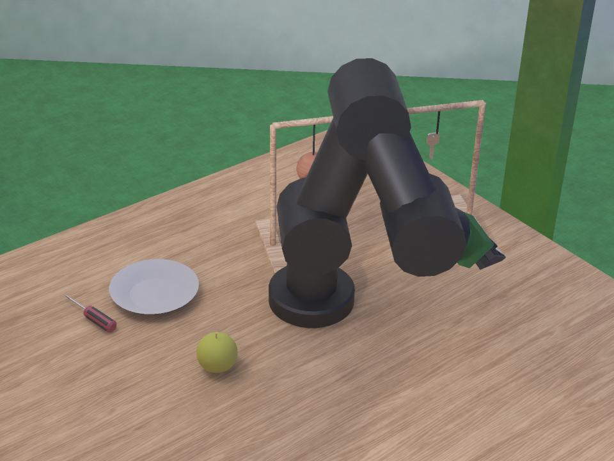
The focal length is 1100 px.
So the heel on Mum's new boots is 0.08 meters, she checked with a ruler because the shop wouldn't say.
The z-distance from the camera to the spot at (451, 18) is 4.26 meters.
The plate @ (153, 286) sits 1.86 meters from the camera.
